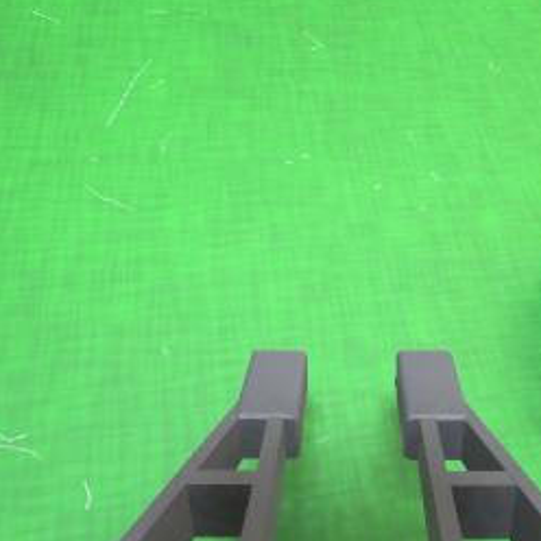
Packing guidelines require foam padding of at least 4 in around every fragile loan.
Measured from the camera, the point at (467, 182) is 7 in away.
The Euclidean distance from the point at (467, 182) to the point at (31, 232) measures 5 in.
